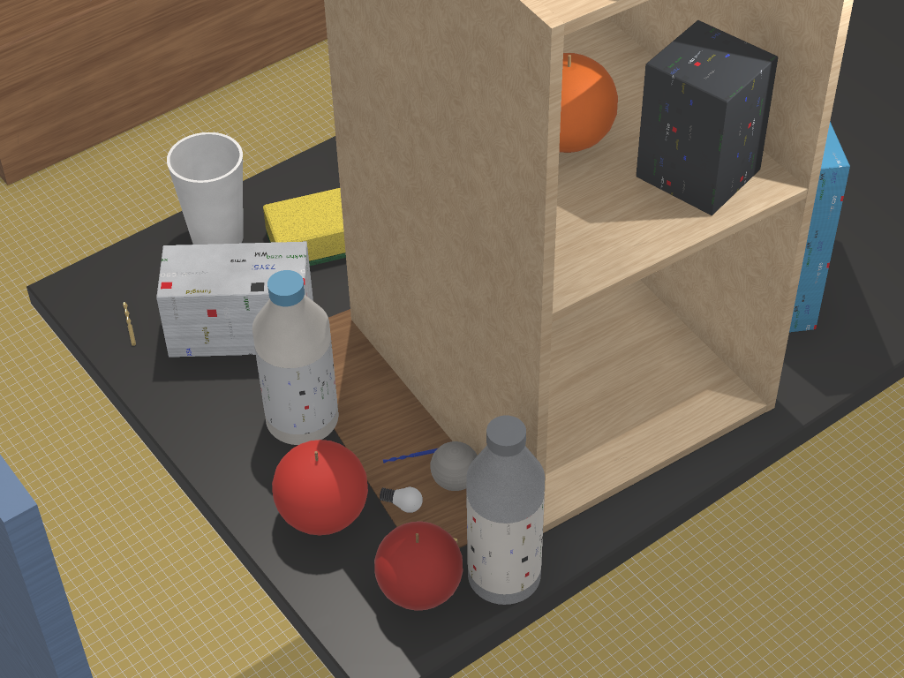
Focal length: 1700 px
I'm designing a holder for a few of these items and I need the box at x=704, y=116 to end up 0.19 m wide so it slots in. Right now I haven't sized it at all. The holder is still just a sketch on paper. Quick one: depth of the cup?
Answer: roughly 1.62 m
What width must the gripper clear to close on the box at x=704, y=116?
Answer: roughly 0.1 m
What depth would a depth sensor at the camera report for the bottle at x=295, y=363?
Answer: roughly 1.44 m
